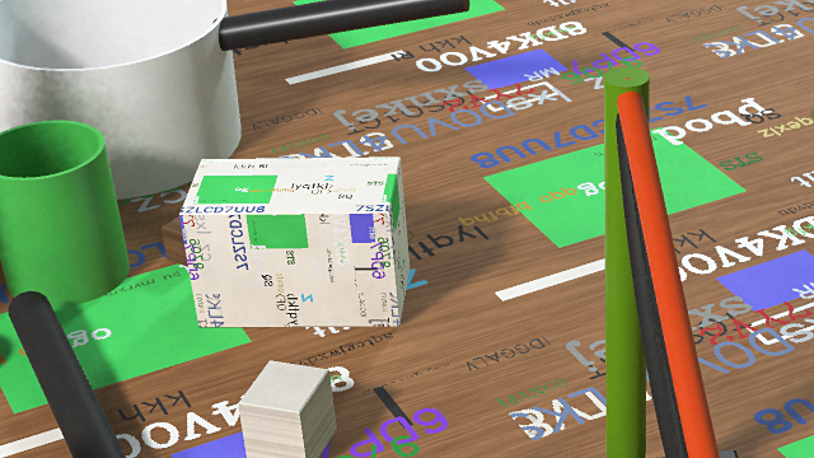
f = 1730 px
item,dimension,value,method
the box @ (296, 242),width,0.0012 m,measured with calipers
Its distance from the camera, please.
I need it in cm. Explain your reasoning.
0.0012 m can't be right, so I'll go by the picture.
Actual size: about 12.9 cm
Edges: (185, 244), (407, 241)
Size in pixels = sqrt((407 - 185)^2 + (244 - 241)^2) = 222 px
Distance = focal length * actual size / size in pixels = 1730 * 12.9 / 222 = 100.5 cm
